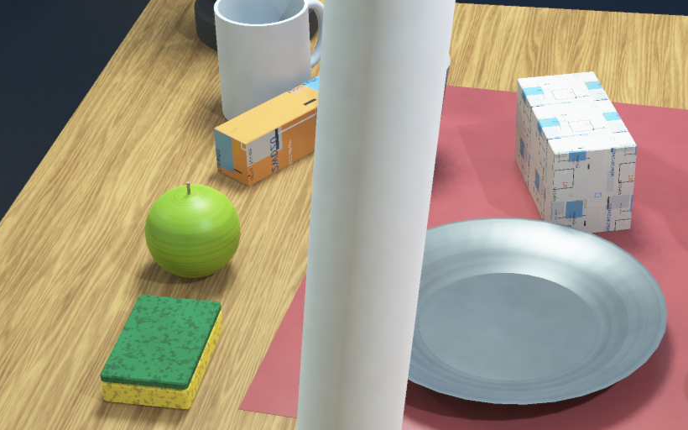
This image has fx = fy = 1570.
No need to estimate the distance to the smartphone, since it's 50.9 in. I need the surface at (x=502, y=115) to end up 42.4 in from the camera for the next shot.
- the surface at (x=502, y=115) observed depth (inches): 55.7
